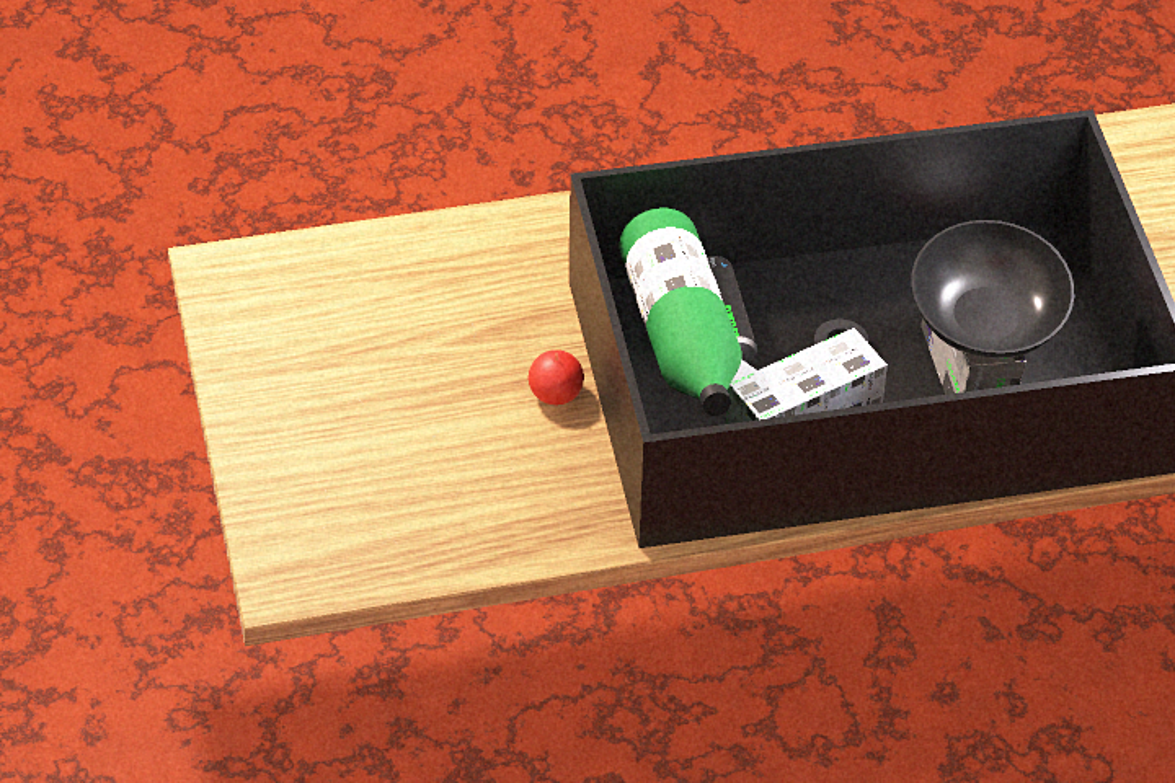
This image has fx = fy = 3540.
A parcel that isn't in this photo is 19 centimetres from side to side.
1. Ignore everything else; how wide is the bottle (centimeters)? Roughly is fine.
9 centimetres
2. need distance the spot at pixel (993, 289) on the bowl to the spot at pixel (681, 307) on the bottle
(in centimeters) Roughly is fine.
36 centimetres
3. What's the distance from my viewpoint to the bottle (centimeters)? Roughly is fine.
376 centimetres
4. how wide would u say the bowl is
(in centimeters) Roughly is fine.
17 centimetres
